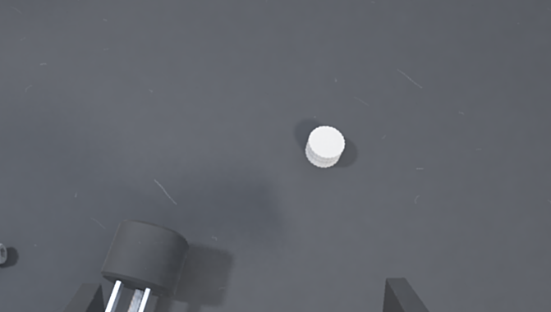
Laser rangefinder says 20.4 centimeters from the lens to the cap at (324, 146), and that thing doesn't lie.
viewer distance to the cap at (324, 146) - 20.4 centimeters
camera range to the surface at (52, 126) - 20.8 centimeters
